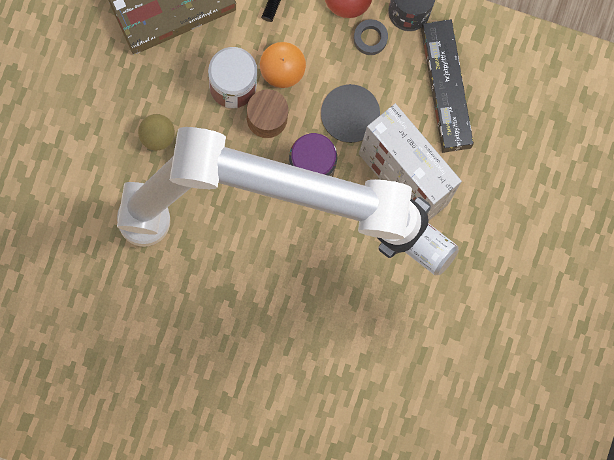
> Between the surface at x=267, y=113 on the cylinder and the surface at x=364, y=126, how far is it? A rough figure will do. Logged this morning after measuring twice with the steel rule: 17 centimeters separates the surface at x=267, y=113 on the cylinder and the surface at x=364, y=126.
17 centimeters.
